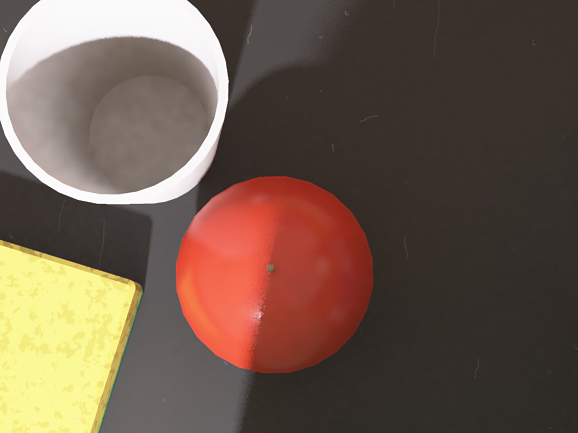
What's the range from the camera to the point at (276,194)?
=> 58.2 cm
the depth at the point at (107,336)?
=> 60.5 cm
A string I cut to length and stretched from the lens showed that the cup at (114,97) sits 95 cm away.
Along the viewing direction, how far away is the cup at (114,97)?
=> 95 cm
